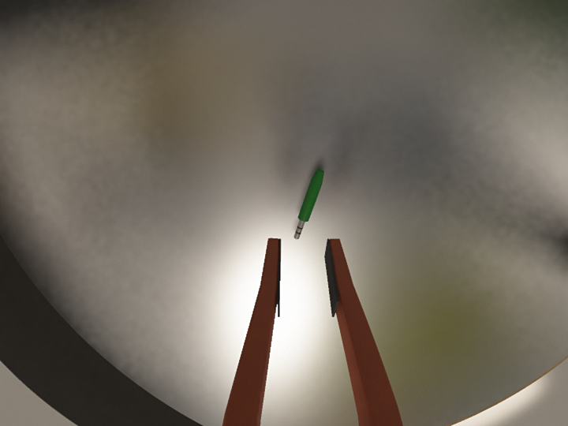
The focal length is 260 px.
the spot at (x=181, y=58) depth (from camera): 12 cm
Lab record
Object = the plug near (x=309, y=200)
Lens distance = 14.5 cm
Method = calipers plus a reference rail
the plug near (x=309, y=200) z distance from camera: 14.5 cm
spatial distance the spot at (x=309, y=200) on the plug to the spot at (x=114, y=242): 15.6 cm
